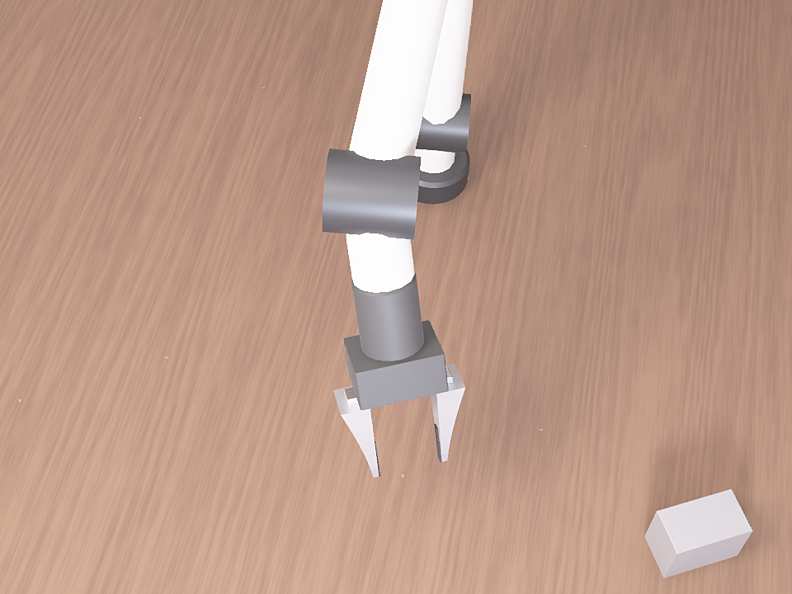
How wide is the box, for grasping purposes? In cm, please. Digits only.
6.2
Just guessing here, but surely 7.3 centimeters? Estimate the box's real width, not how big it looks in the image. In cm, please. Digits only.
6.2
